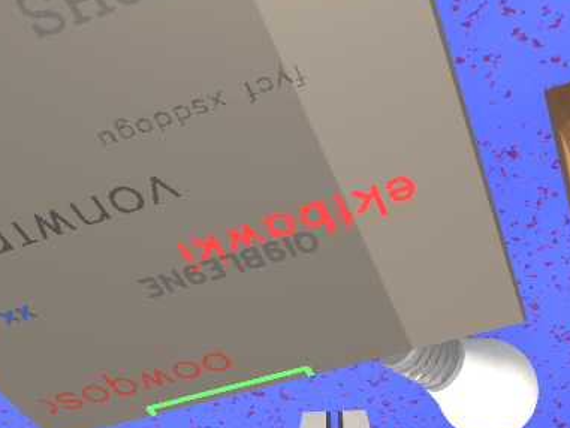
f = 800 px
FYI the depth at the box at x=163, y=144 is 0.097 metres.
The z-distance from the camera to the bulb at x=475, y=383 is 0.131 metres.
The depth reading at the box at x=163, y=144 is 0.097 metres.
